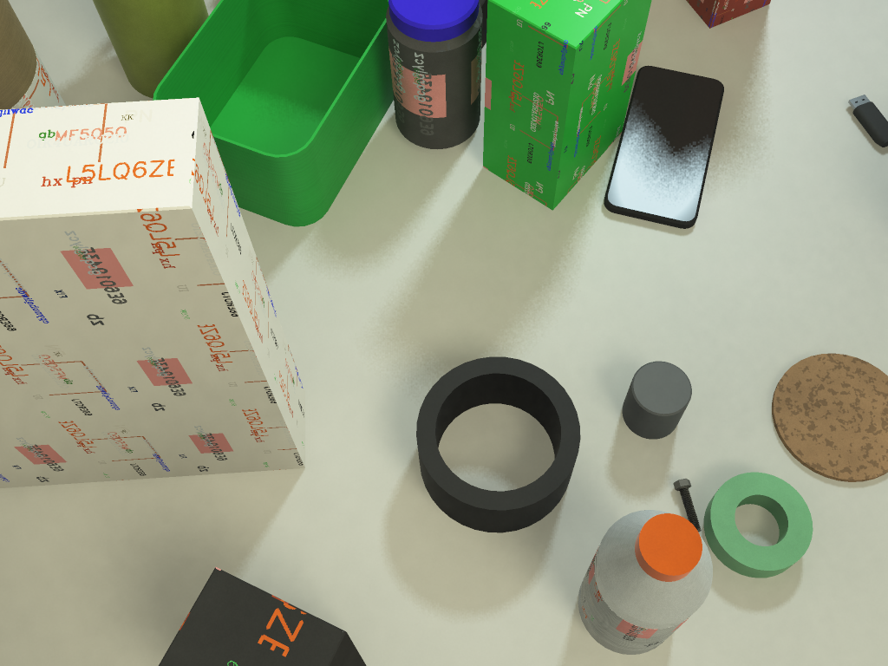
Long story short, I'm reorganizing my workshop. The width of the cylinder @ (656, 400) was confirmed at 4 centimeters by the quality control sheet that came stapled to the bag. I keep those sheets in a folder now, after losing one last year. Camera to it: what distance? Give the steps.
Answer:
Physical size = 4.0 cm (your figure)
Edges: (629, 389), (684, 411)
Apparent size = √((684 − 629)² + (411 − 389)²) = 59 px
Focal length ≈ 970 px
Depth = focal length × physical size ÷ apparent size = 970 × 4.0 ÷ 59 = 65.8 cm
